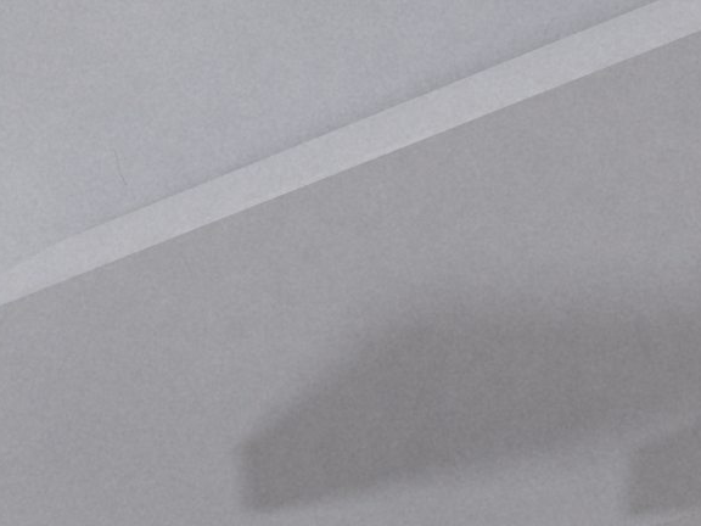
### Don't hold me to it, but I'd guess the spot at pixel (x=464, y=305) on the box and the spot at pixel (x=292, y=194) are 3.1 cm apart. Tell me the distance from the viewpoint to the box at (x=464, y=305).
10.6 cm

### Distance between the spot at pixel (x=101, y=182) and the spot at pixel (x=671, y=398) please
15.2 cm

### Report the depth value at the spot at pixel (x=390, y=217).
10.2 cm

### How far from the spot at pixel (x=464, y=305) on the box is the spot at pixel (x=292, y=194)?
3.2 cm

